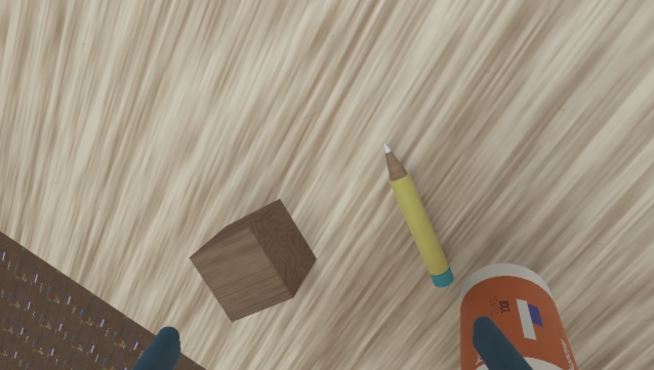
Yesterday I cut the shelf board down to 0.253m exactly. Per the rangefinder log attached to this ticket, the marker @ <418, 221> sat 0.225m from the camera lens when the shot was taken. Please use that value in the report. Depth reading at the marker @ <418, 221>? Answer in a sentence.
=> Relative to the camera, the marker @ <418, 221> sits at a depth of 0.225m.
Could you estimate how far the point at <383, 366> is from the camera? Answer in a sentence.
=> The camera sees the point at <383, 366> at a depth of 0.274m.
